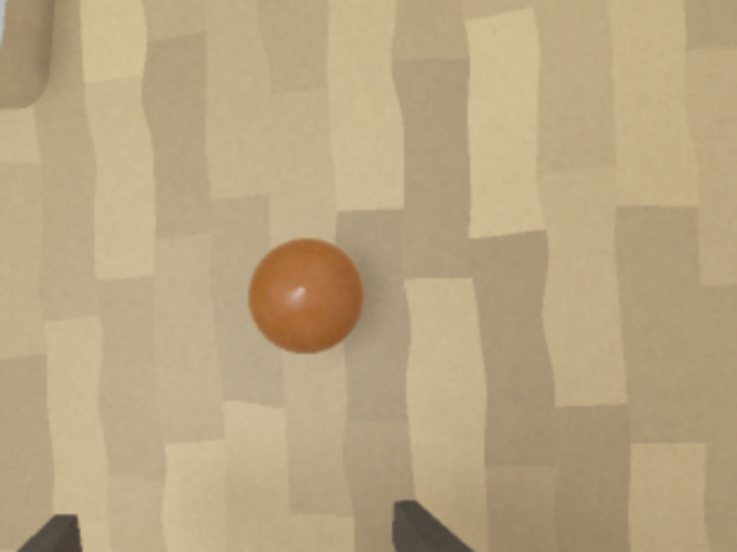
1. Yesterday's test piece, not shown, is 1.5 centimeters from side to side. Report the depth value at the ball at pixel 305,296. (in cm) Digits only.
17.7
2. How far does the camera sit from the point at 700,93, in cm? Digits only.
23.3
